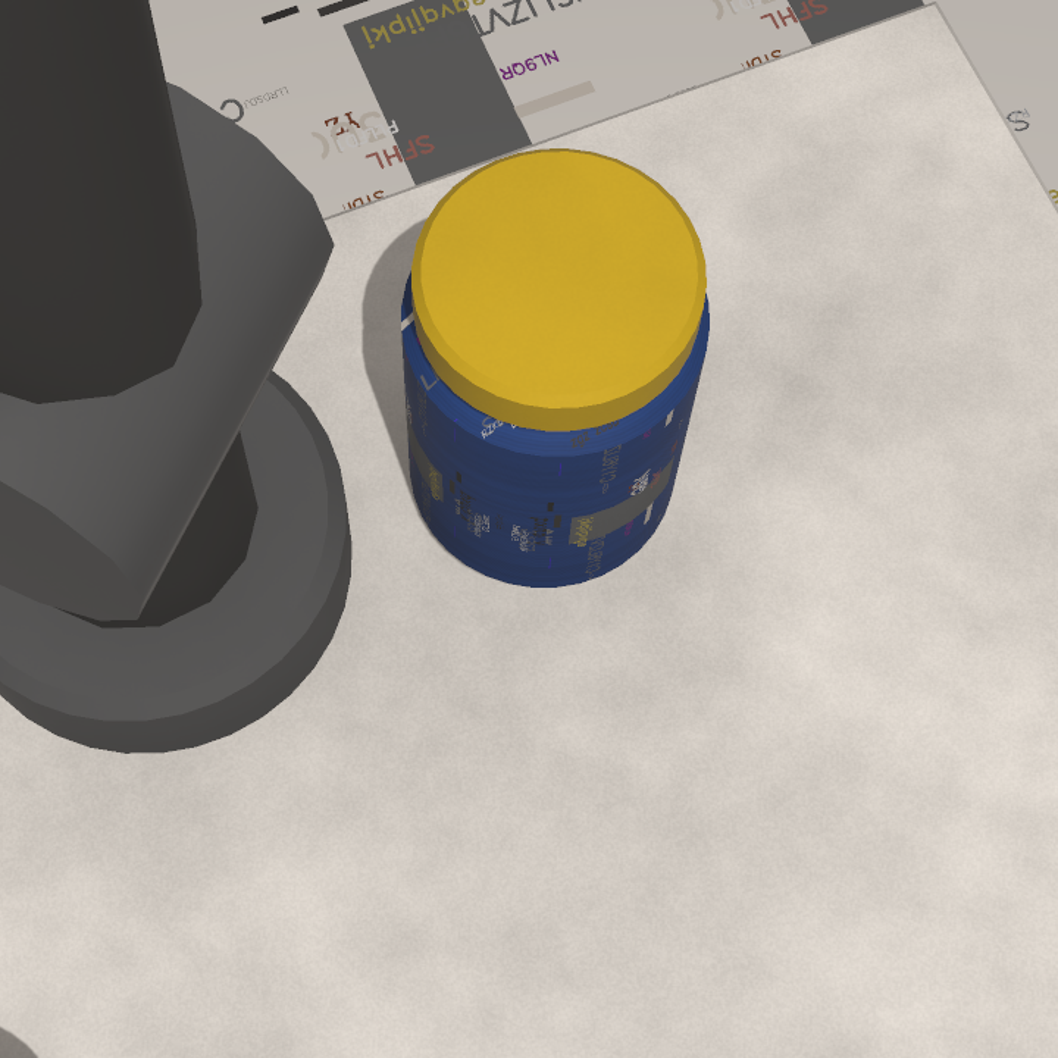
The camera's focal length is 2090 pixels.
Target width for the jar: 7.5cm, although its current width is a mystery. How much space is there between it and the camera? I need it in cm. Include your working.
True size ≈ 6.2 cm
Edges: (404, 368), (701, 368)
Size in pixels = 701 − 404 = 297 px
Distance = focal length × true size / size in pixels = 2090 × 6.2 / 297 = 43.6 cm
